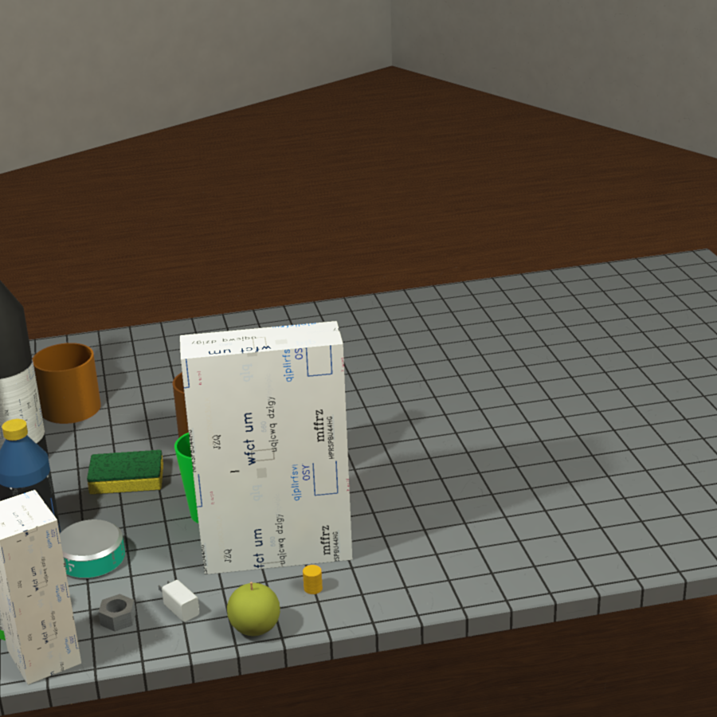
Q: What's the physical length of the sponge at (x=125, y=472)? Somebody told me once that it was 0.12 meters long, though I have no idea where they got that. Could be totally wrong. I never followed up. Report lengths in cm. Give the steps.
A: Depth ≈ 179.0 cm
Endpoints: (88, 474), (163, 469)
Size in the image = √((163 − 88)² + (474 − 469)²) = 75 px
Focal length ≈ 1320 px
Real size = depth × size in the image / focal length = 179.0 × 75 / 1320 = 10.2 cm
